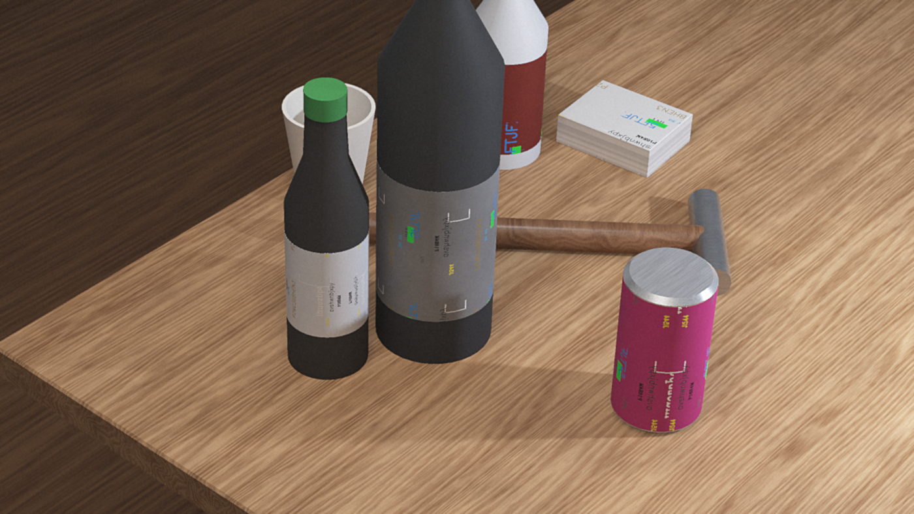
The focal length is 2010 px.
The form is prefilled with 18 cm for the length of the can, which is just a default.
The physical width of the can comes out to 6 cm.
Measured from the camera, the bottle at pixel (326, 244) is 140 cm away.
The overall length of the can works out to 13 cm.
